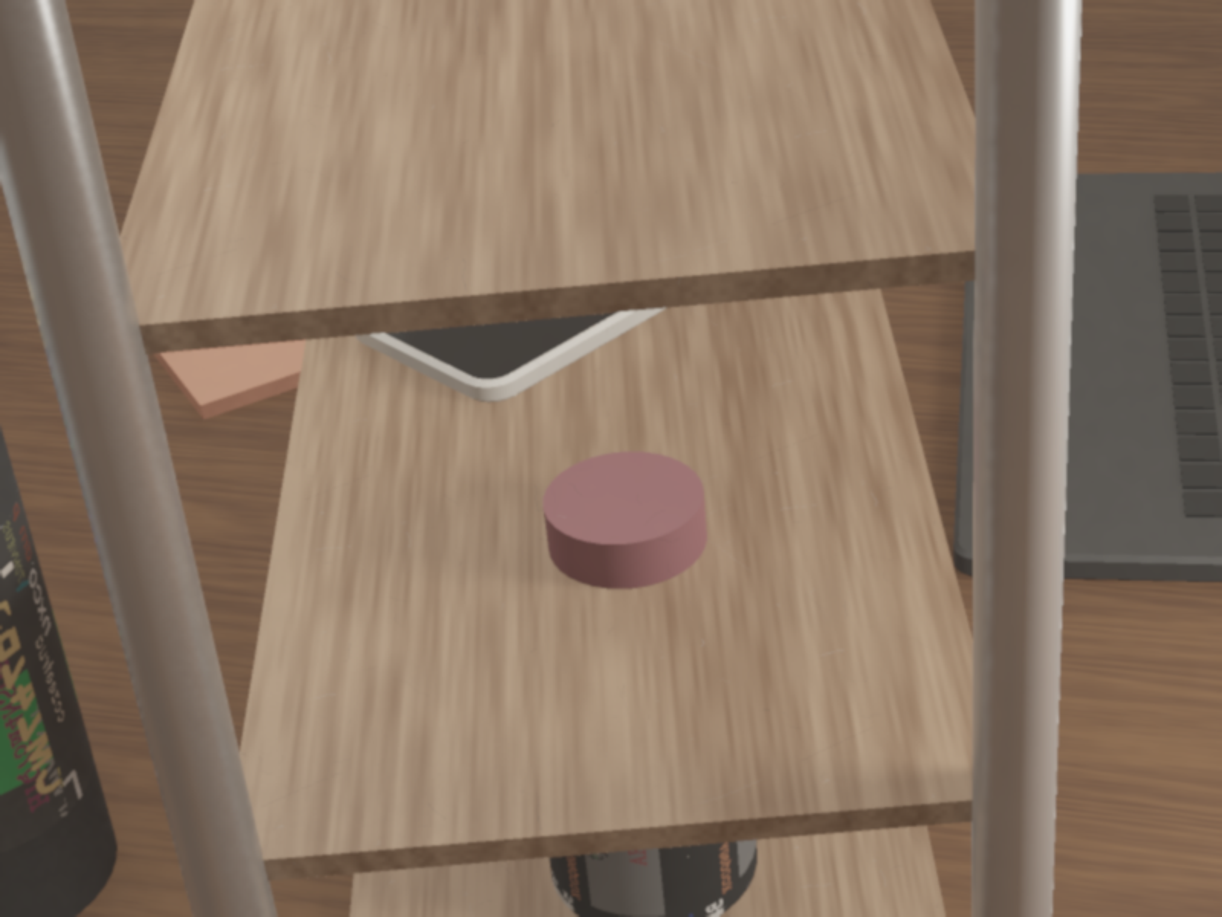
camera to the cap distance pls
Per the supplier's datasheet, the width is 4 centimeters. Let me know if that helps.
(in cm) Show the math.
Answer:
Actual span = 4.0 cm (as stated)
Edge pixels: (546, 528), (704, 512)
Apparent span = sqrt((704 - 546)**2 + (528 - 512)**2) = 159 px
Focal length ~ 2270 px
Depth = focal length * actual span / apparent span = 2270 * 4.0 / 159 = 57.1 cm
